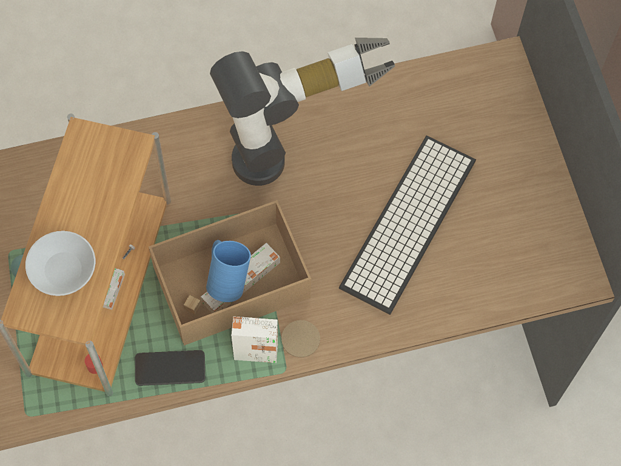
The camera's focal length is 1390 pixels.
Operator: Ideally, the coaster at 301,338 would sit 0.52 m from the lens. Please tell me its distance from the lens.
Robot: ~3.05 m
